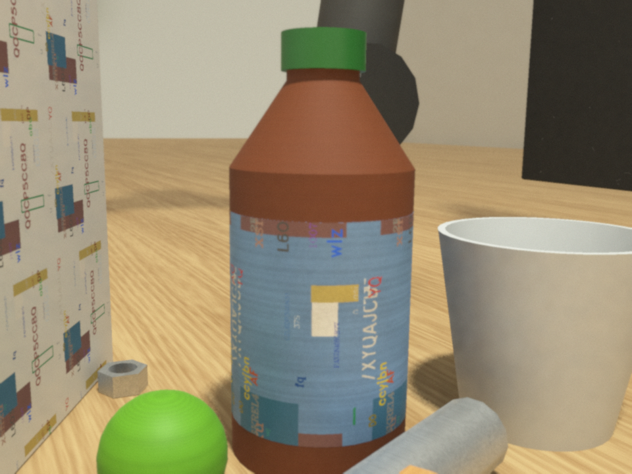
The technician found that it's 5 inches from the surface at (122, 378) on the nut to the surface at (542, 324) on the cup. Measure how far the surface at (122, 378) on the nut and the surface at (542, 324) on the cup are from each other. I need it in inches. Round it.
5 inches.

